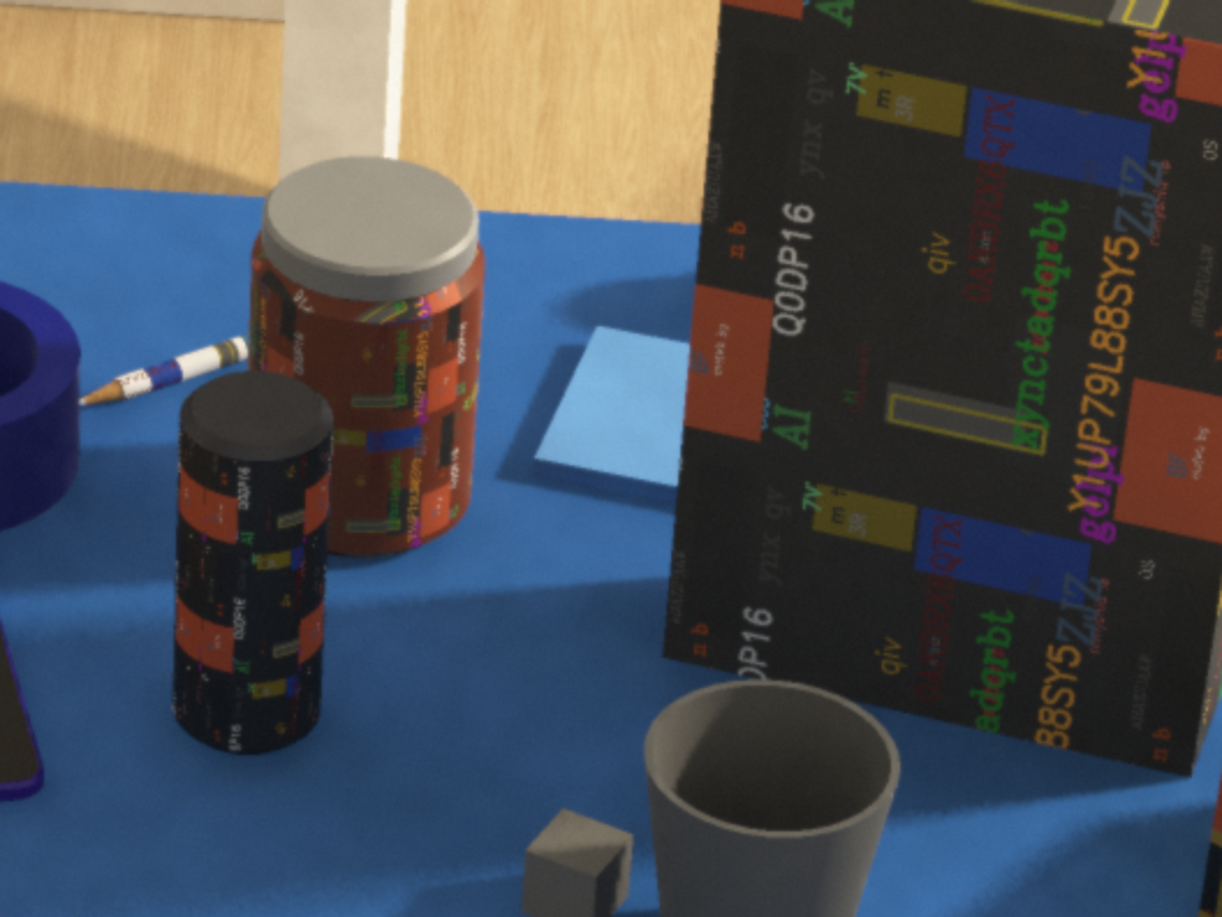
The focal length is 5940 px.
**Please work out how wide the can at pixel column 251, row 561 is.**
Maybe 0.05 m.

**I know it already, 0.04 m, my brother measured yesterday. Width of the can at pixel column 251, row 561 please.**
That's given as 0.04 m.

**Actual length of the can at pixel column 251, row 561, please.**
0.11 m end to end.

